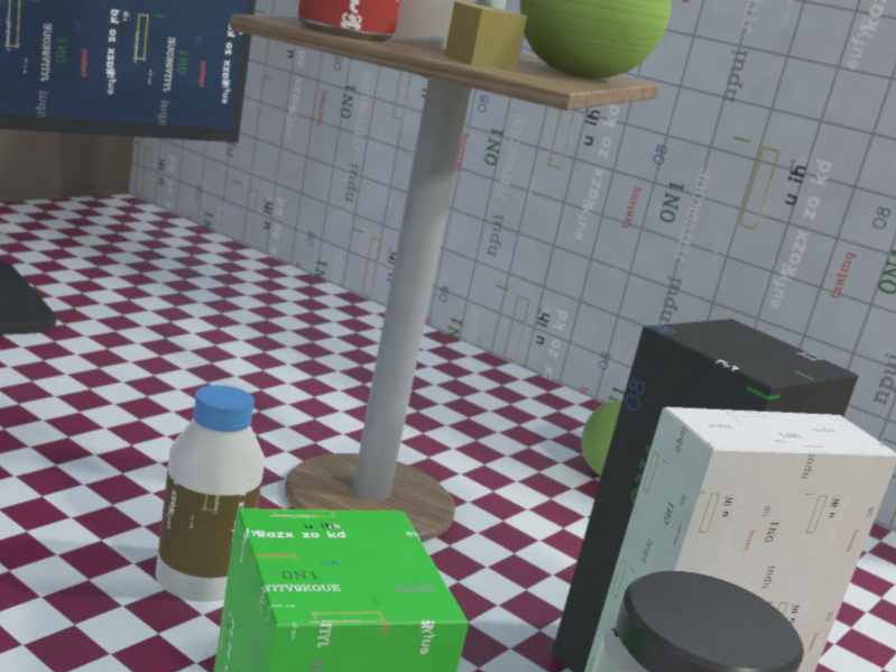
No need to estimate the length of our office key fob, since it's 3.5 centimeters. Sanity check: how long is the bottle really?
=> 11.6 centimeters
